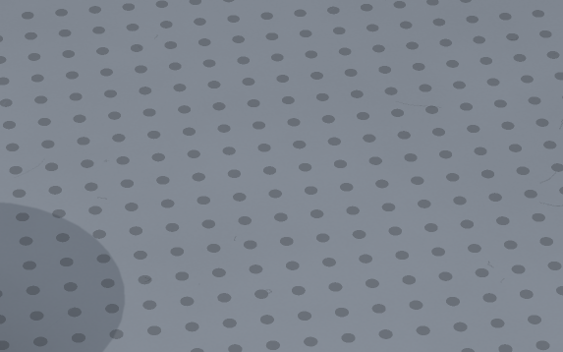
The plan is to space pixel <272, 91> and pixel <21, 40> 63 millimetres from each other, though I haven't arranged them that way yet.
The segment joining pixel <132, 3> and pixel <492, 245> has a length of 147 millimetres.
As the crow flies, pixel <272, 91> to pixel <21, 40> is 77 millimetres.
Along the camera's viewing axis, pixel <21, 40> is 895 millimetres out.
